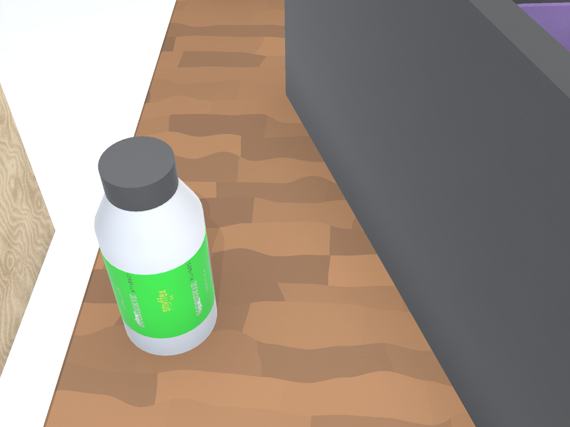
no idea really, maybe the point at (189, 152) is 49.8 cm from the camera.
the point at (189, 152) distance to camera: 43.5 cm
